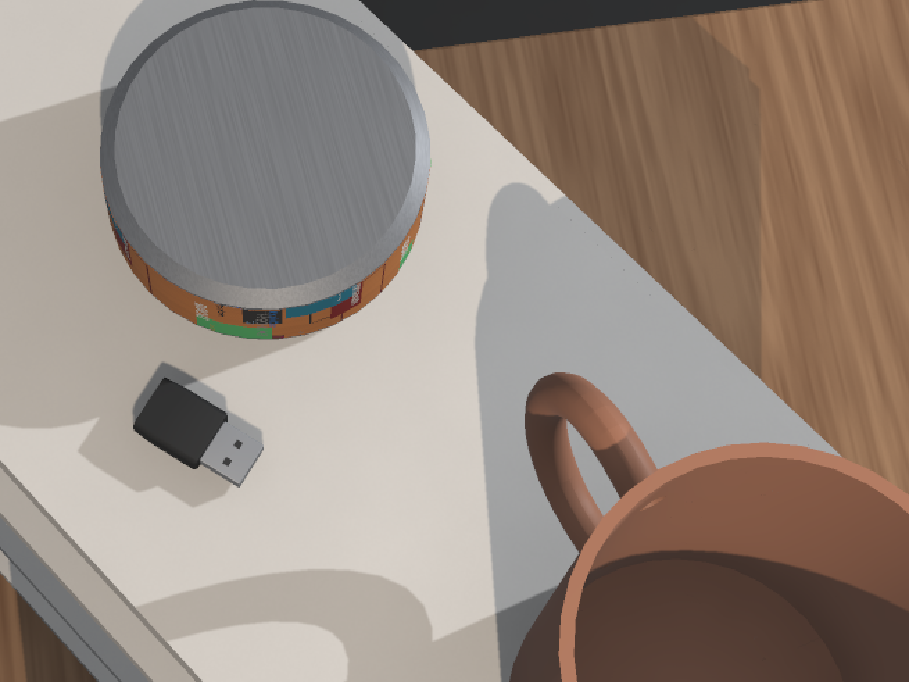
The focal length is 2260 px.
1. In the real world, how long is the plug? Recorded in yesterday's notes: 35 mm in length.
35 mm, as you mentioned.
